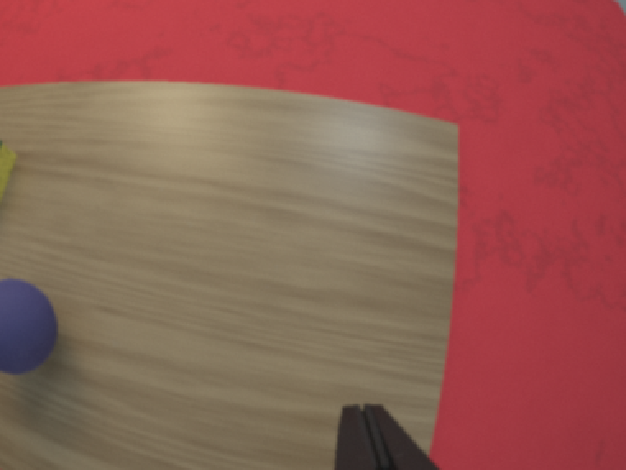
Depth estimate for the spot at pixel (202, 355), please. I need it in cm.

23.8 centimetres.

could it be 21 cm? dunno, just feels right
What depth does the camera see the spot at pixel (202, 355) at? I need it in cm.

23.8 centimetres.

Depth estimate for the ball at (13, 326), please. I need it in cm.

18.2 centimetres.

